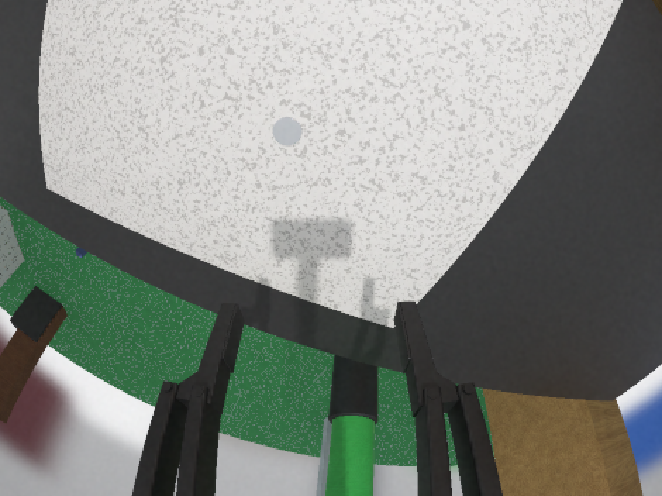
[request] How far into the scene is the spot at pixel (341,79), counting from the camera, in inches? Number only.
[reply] 6.4
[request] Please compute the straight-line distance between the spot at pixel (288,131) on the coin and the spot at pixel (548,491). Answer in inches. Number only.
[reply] 50.8
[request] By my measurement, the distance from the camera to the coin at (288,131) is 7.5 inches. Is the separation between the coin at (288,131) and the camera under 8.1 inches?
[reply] Yes.
